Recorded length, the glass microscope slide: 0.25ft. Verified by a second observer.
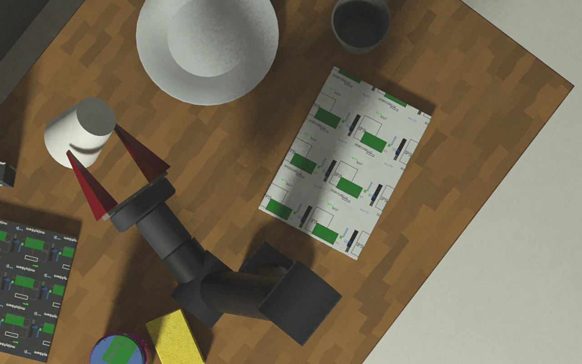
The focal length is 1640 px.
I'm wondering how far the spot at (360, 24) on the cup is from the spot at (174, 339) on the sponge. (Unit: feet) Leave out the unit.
1.8
